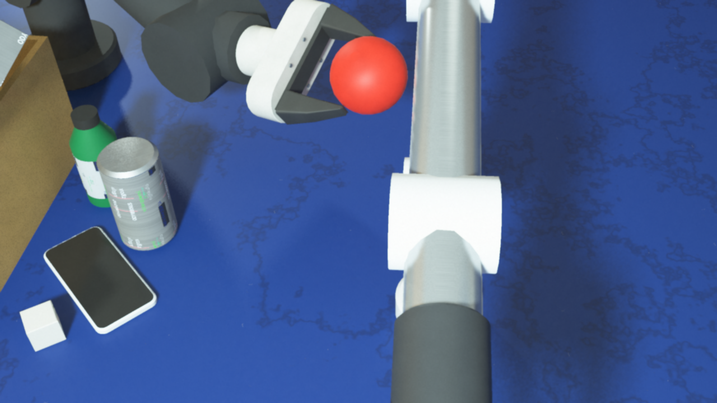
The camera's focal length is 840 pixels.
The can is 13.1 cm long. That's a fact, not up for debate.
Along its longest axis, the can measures 13.1 cm.
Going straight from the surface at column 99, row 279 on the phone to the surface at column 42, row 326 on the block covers 9.1 cm.
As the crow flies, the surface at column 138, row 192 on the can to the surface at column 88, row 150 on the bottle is 10.4 cm.
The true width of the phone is 7.1 cm.
